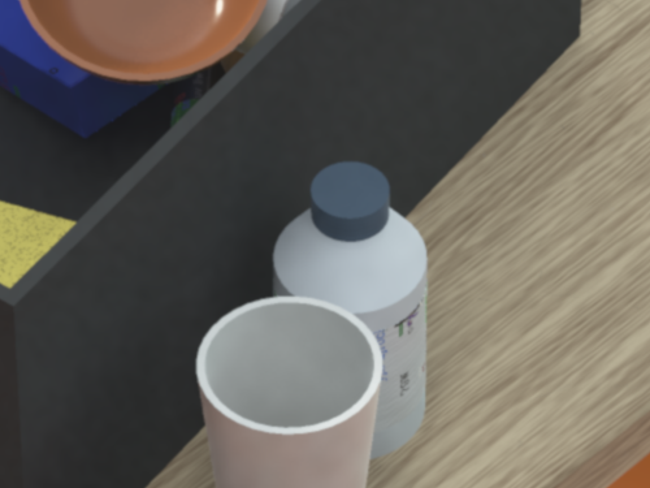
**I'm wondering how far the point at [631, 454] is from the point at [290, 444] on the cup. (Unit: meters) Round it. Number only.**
0.2

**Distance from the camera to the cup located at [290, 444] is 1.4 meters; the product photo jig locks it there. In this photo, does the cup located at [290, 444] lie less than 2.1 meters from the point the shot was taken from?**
yes

